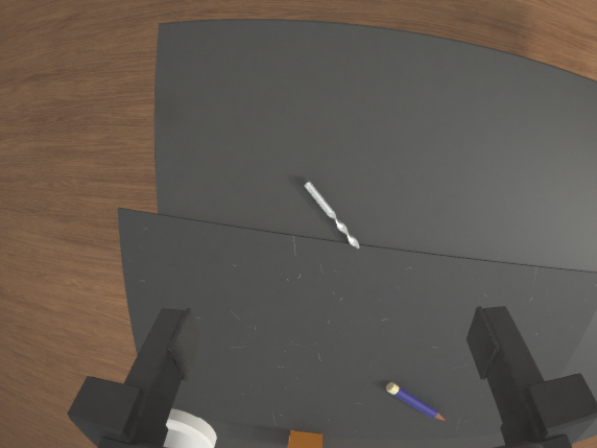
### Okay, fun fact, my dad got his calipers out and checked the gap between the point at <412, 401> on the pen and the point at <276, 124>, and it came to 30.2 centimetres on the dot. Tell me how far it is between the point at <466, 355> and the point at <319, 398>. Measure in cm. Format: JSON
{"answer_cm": 15.9}

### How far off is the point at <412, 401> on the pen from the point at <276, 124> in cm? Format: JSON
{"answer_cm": 30.2}

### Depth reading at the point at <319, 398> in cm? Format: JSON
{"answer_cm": 33.6}

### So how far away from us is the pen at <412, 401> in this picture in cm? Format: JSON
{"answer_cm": 31.9}

